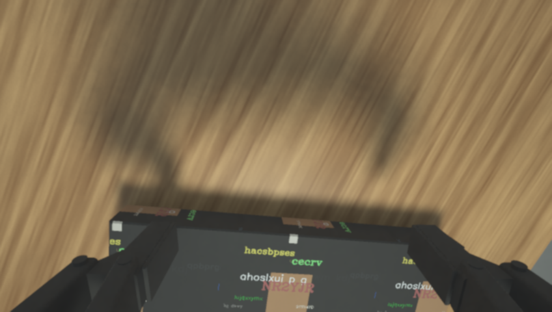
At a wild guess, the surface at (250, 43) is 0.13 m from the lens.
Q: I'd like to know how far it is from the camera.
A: about 0.145 m
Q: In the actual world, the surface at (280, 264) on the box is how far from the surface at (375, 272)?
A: about 0.053 m
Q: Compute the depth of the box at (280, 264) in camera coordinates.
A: about 0.149 m
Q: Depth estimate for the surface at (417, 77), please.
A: about 0.157 m
